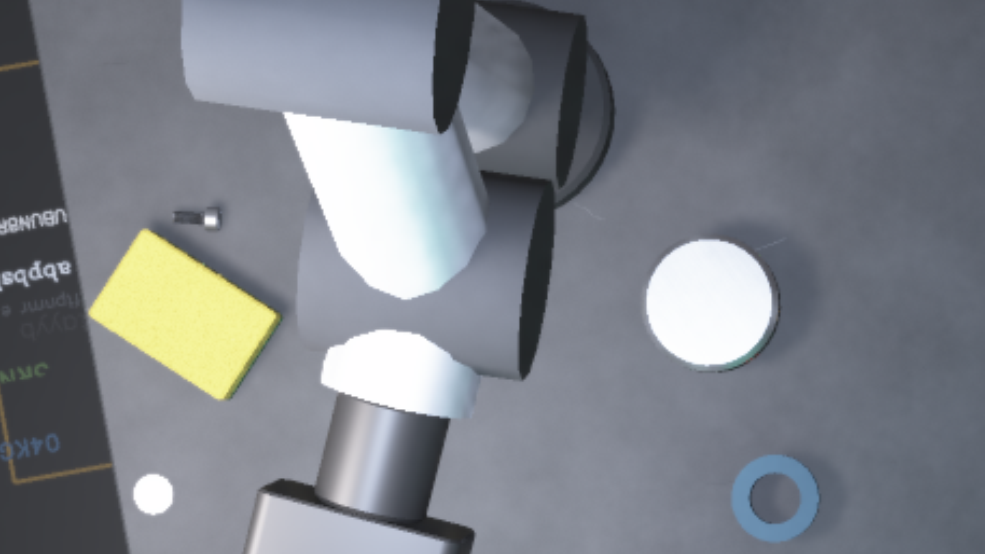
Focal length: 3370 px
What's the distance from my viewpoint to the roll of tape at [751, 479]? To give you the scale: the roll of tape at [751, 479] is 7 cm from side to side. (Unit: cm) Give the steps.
Physical size = 7.0 cm (from the question)
Endpoints: (731, 497), (817, 497)
Size in pixels = 817 − 731 = 86 px
Depth = focal length × physical size ÷ size in pixels = 3370 × 7.0 ÷ 86 = 274.3 cm
